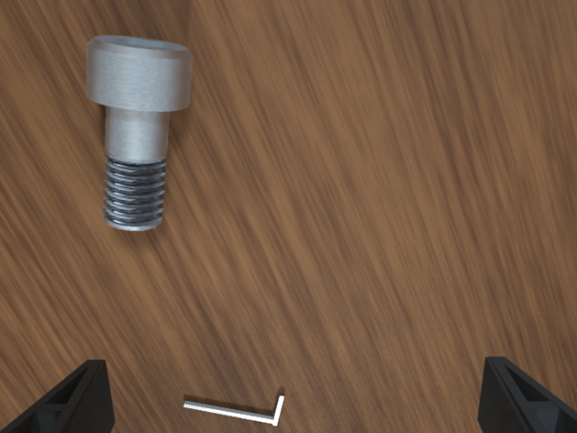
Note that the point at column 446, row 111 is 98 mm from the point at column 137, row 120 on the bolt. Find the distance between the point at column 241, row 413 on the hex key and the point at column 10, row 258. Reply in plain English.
I get 108 mm.
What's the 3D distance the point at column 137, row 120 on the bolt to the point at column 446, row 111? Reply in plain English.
It's 98 mm.
